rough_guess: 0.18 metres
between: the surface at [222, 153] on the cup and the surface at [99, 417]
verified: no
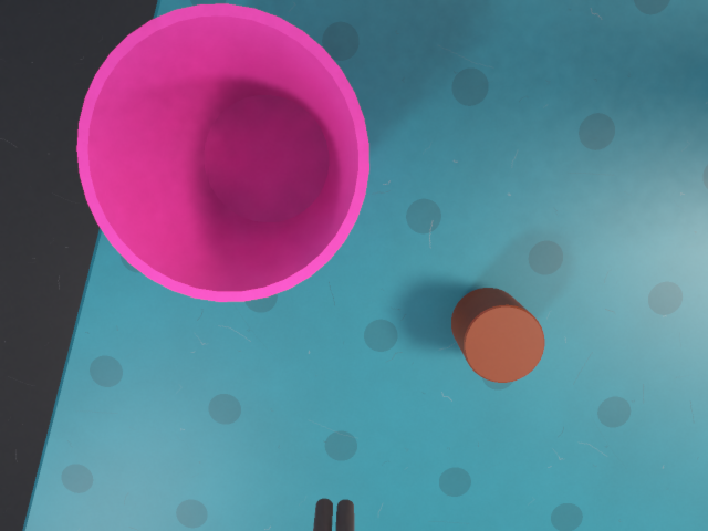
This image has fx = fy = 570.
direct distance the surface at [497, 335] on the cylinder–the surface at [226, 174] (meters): 0.124
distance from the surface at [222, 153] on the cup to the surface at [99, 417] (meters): 0.131
